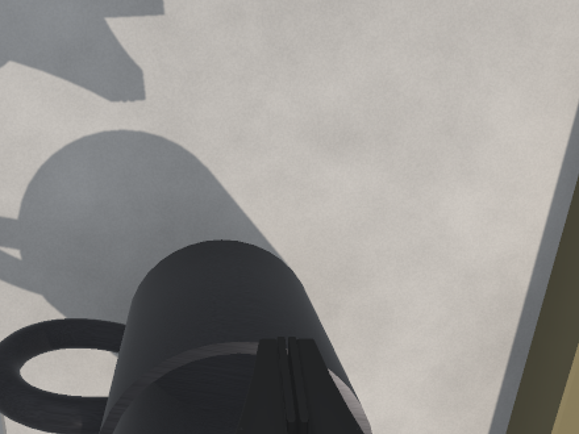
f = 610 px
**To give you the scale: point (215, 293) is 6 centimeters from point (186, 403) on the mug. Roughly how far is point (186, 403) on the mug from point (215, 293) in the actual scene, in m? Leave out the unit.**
0.06

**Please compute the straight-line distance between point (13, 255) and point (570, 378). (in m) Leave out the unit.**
0.152

